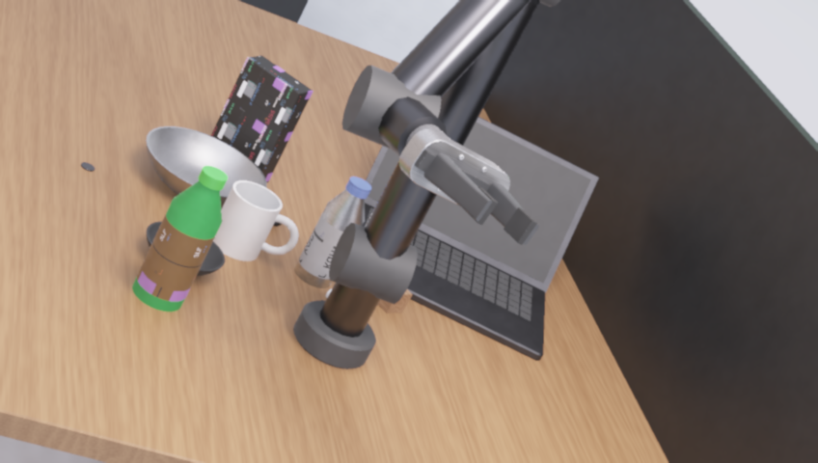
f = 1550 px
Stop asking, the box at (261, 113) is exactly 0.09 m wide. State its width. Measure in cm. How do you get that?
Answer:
Physical size = 9.0 cm, as given
Answer: 9.0 cm
